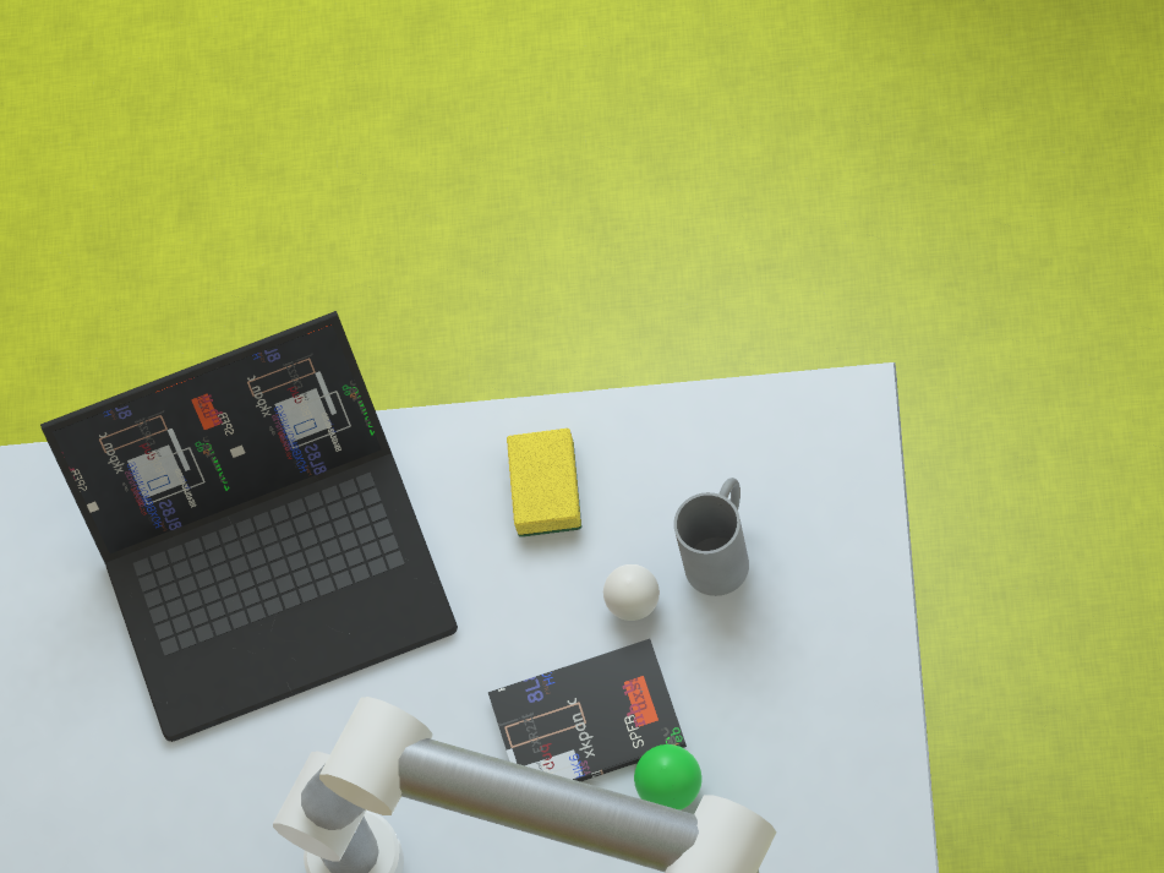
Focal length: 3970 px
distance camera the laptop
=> approximately 4.1 m
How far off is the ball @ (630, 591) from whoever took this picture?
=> approximately 3.96 m
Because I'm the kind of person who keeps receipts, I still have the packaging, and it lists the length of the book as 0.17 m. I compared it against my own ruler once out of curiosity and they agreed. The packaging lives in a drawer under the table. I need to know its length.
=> 0.17 m
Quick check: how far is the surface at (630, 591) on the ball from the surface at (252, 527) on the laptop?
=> approximately 0.41 m
